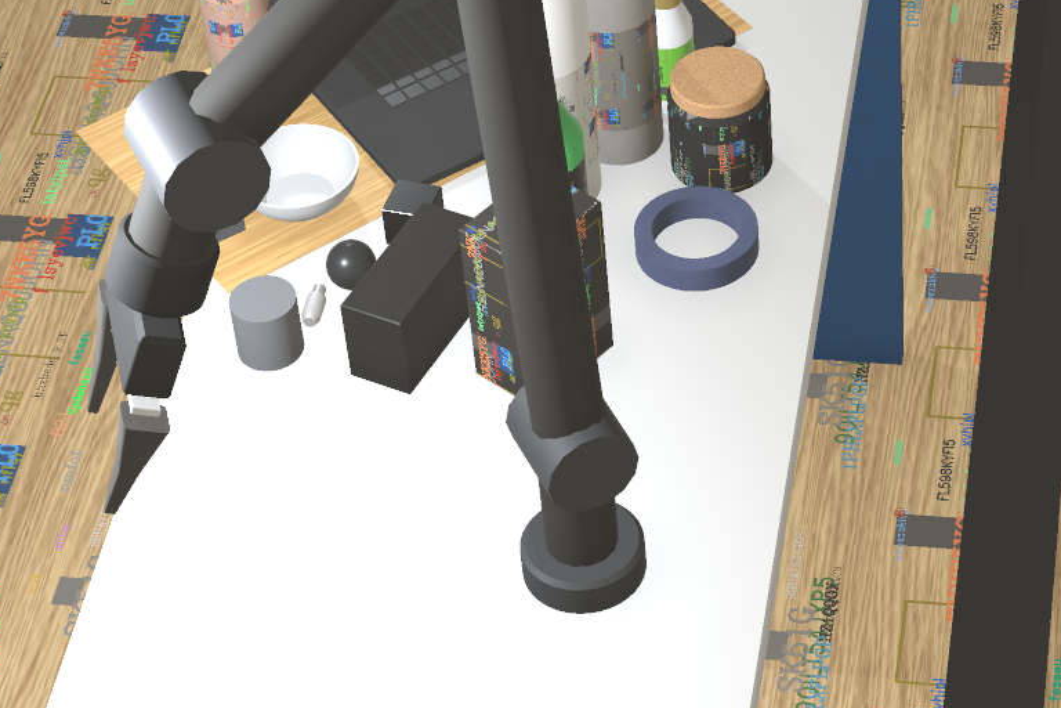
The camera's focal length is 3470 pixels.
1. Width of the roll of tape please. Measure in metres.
0.1 meters
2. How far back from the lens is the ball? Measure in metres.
2.91 meters
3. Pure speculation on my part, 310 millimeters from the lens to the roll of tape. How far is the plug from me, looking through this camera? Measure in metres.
2.9 meters
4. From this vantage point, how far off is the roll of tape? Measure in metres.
2.9 meters
